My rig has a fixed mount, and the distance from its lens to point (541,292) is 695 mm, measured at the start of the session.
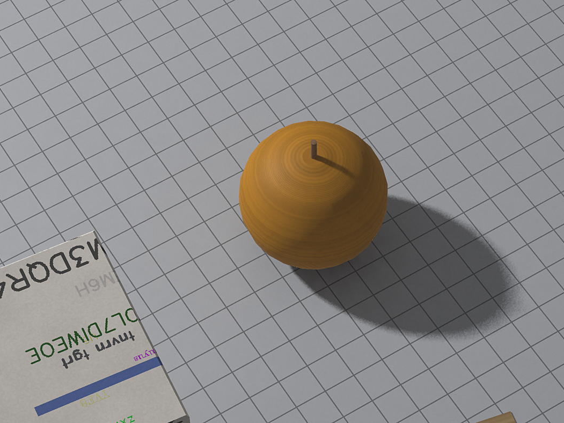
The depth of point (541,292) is 695 mm.
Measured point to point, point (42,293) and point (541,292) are 221 mm apart.
